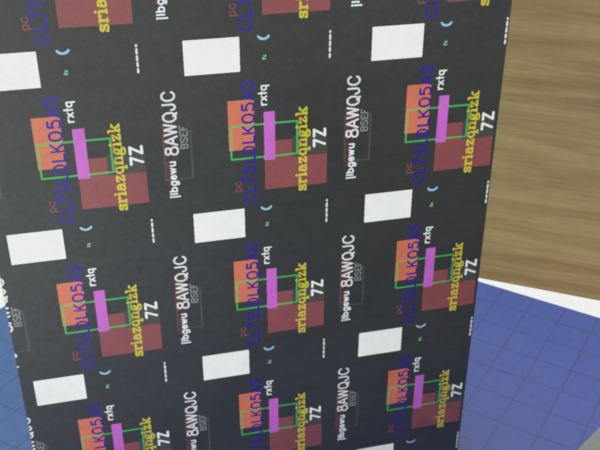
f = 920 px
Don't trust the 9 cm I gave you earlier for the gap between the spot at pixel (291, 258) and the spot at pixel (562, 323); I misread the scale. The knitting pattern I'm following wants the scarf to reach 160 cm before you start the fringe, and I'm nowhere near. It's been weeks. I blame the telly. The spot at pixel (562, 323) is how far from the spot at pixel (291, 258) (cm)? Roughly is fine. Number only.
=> 27
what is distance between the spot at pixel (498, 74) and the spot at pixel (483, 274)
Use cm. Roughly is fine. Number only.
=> 60
